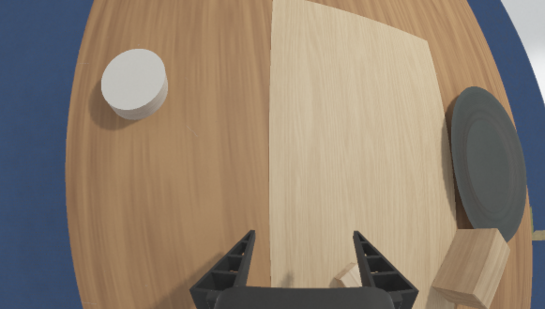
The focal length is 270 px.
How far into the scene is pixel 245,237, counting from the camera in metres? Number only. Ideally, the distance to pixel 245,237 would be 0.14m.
0.165
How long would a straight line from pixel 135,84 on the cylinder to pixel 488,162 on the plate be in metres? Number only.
0.436
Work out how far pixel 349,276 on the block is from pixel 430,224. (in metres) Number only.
0.121
